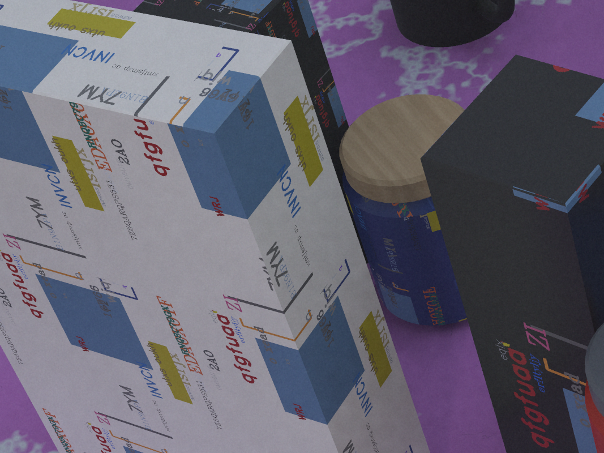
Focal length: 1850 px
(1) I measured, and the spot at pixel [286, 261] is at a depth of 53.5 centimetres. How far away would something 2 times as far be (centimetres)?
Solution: 107 centimetres.
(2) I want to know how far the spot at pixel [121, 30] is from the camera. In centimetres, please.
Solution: 53.8 centimetres.
